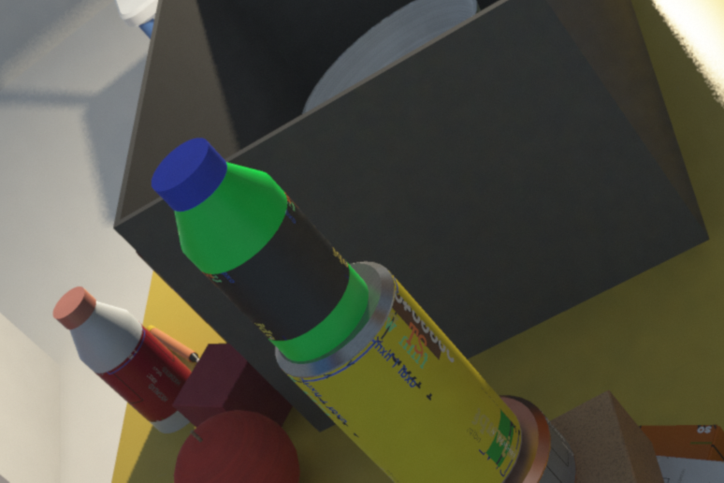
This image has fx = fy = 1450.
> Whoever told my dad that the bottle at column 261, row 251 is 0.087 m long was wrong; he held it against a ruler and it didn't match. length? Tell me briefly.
Roughly 0.112 m.
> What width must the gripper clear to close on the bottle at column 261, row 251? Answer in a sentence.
It's about 0.048 m across.
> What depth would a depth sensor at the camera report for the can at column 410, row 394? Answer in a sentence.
That's 0.653 m.
